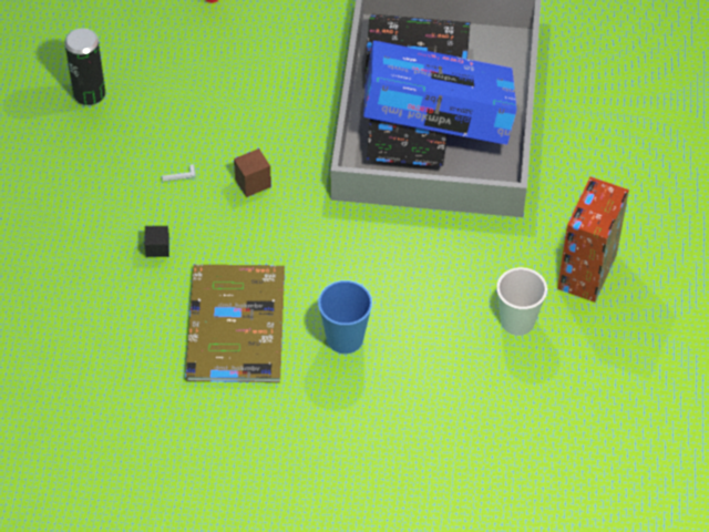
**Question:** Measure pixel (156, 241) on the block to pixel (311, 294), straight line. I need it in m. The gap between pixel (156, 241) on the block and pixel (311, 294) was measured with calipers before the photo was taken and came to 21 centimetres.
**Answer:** Straight line: 0.21 metres.

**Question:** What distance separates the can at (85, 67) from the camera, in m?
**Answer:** 2.68 metres.

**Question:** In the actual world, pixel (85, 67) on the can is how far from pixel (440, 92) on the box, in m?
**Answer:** 0.48 metres

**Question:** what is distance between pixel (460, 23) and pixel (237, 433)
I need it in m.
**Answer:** Straight line: 0.67 metres.

